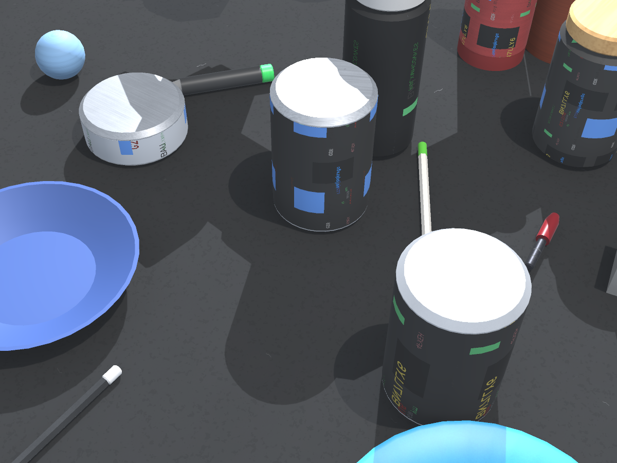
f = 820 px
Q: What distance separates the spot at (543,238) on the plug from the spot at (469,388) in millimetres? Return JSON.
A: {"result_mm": 178}
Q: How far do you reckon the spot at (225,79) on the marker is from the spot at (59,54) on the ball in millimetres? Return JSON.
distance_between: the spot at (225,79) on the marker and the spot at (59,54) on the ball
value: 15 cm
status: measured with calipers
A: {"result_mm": 150}
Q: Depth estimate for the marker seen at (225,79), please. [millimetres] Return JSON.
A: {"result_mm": 748}
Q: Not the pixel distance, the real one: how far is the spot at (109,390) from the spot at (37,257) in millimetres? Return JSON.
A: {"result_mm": 133}
